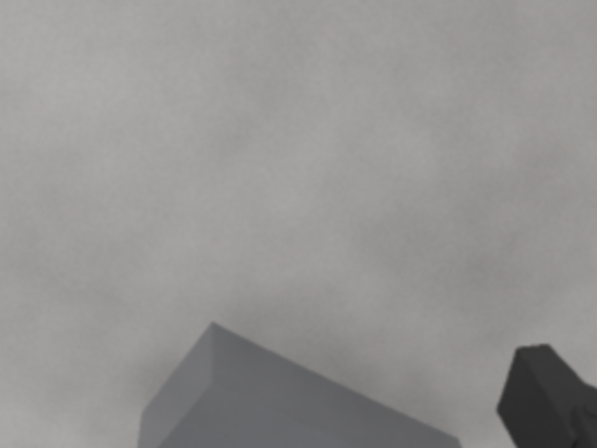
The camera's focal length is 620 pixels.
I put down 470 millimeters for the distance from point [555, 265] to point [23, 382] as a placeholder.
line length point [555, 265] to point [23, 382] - 128 millimeters
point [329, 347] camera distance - 138 millimeters
